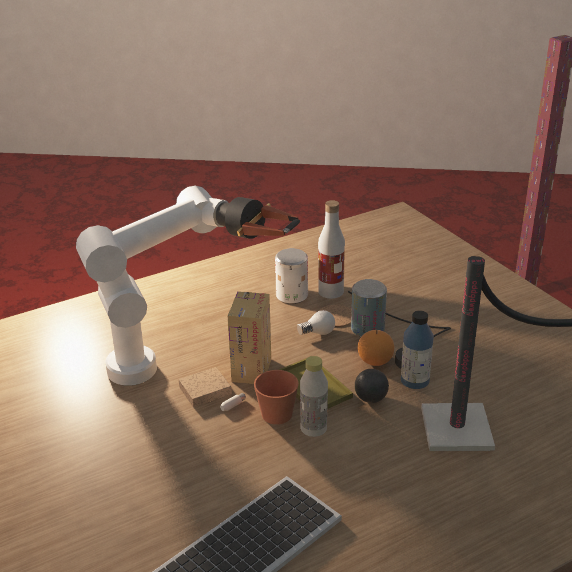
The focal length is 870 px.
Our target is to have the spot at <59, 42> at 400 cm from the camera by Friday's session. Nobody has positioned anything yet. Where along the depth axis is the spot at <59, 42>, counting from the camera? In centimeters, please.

Approximately 397 cm.

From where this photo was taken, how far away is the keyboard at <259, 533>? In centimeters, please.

About 140 cm.

